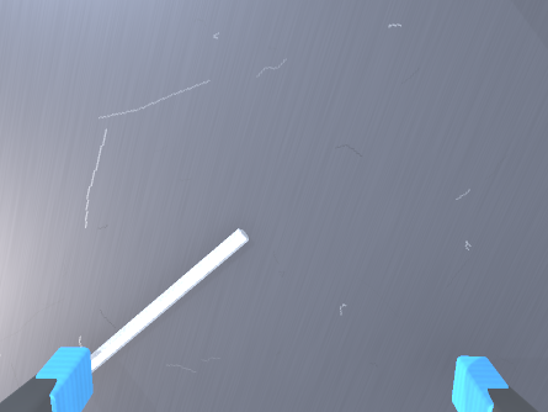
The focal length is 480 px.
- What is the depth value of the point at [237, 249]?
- Roughly 12.8 cm from the viewpoint.
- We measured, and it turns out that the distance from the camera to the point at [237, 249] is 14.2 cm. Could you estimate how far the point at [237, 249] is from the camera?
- The stated value is 14.2 cm.
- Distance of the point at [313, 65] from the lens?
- Depth: 13 cm.
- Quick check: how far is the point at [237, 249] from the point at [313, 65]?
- 5.6 cm
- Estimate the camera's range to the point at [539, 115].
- The depth is 13.4 cm.
